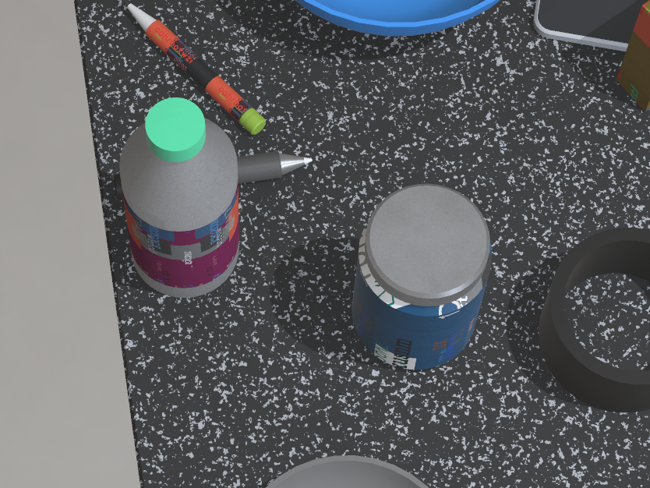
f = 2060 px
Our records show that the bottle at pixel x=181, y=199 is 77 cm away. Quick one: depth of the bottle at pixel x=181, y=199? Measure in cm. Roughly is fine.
77 cm
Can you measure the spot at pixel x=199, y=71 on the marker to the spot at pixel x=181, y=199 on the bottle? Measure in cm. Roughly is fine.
about 13 cm
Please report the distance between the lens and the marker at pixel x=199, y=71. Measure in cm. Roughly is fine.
about 88 cm
